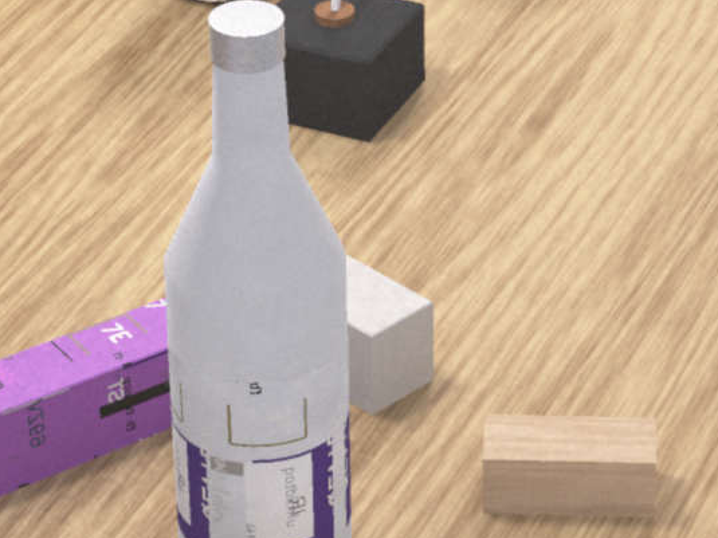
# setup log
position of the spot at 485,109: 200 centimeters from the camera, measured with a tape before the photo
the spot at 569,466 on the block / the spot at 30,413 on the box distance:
27 centimeters
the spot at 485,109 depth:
200 centimeters
